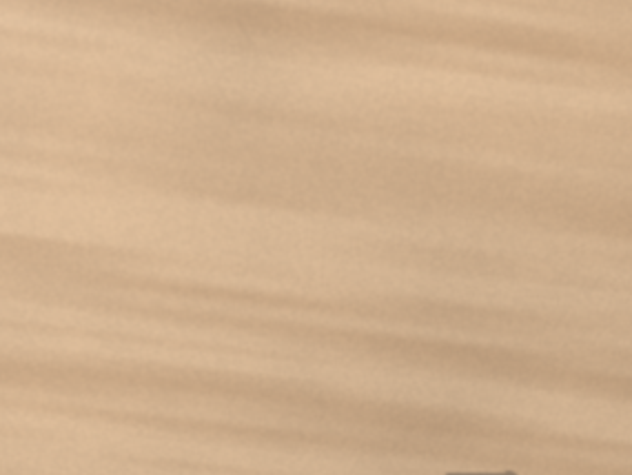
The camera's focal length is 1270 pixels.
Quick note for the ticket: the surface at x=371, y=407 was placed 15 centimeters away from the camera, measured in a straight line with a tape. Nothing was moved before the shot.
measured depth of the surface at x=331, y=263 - 14.7 centimeters
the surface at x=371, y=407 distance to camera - 15 centimeters
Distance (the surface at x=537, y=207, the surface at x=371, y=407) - 3.1 centimeters
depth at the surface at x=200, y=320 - 14.8 centimeters
